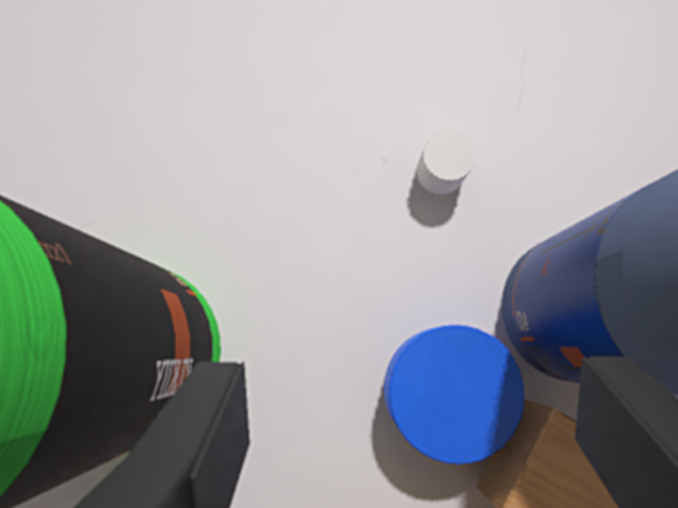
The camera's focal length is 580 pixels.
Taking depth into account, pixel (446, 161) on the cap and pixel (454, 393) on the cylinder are 8.6 cm apart.
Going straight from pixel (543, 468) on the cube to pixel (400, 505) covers 6.1 cm.
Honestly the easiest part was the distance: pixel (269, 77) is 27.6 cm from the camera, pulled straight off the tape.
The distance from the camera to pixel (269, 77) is 27.6 cm.
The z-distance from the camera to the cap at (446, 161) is 24.4 cm.
